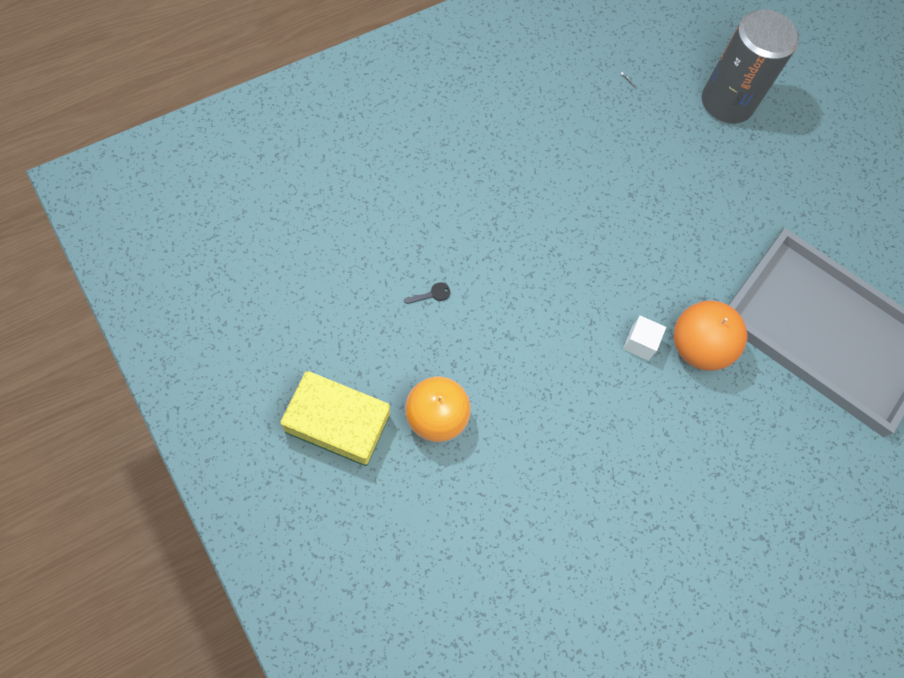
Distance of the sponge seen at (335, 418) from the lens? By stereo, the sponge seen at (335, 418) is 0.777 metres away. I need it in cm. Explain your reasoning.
Distance from the camera = 77.7 cm, as given
So the depth is 77.7 cm.
